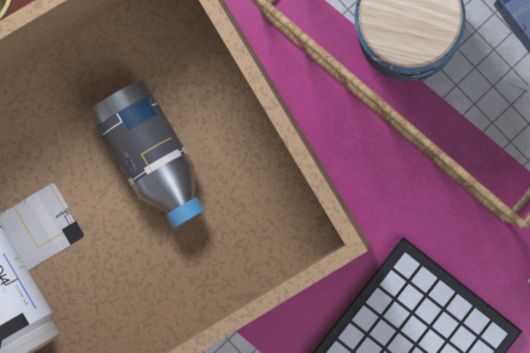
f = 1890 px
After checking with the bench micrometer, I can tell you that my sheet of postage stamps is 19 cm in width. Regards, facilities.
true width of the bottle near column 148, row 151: 5 cm
